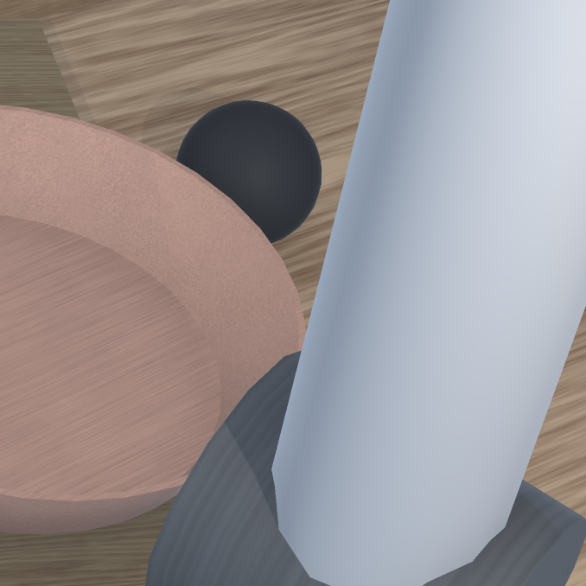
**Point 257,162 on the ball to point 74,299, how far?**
4 inches.

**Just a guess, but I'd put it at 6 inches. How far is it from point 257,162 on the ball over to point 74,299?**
4 inches.

